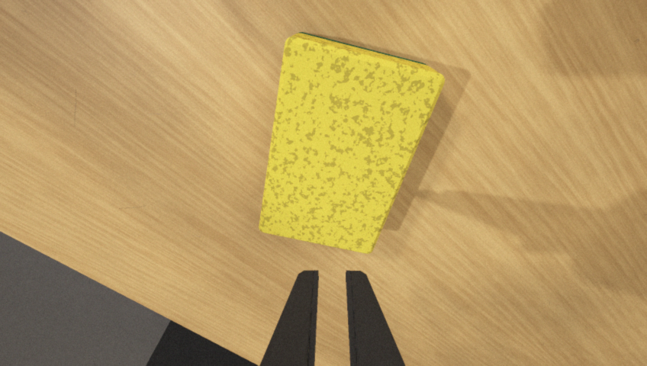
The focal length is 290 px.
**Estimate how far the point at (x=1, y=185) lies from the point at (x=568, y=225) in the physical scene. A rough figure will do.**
~36 cm

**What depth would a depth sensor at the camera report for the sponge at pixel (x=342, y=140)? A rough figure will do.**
Approximately 13 cm.

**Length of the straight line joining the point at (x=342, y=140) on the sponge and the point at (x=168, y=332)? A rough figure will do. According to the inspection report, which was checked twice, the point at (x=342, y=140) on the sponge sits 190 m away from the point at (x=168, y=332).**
Roughly 190 cm. The 190 m figure must have the wrong number or unit.

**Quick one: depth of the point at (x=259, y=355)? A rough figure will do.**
Maybe 27 cm.

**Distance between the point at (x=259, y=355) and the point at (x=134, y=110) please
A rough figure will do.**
That's roughly 23 cm.

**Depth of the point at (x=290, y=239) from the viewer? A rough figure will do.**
Close to 20 cm.

